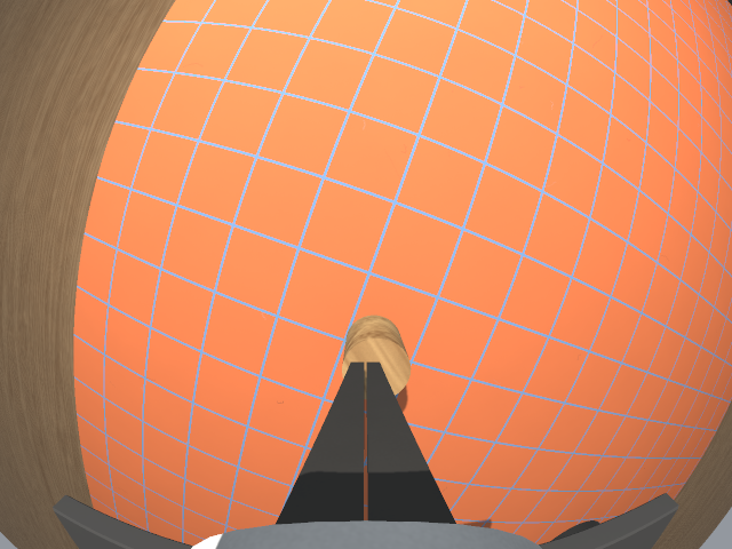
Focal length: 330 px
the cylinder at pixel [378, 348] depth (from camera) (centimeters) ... 15
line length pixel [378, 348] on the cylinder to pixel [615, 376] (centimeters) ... 21
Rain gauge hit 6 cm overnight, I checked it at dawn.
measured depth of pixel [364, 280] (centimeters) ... 19
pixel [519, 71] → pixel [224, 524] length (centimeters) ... 43
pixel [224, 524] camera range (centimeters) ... 22
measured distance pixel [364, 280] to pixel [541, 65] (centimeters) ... 19
